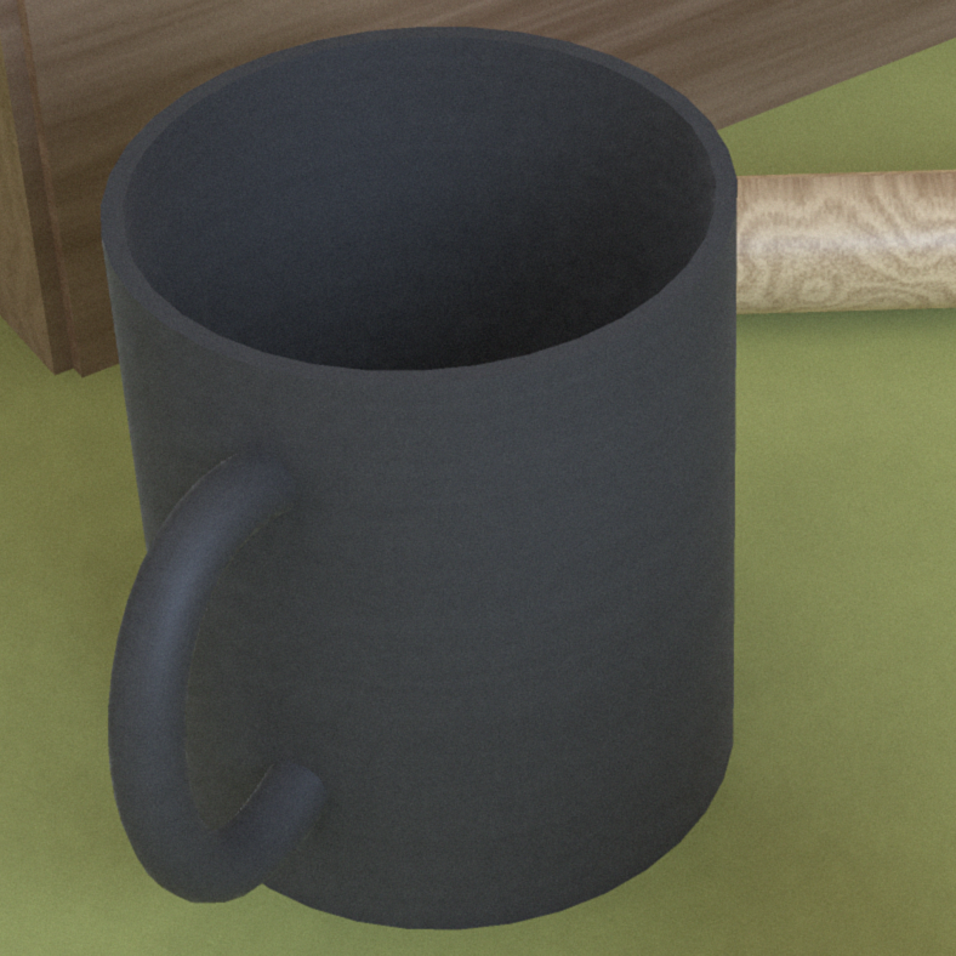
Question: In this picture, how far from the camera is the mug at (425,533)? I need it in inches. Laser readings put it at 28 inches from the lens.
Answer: The camera is 28 inches from the mug at (425,533).

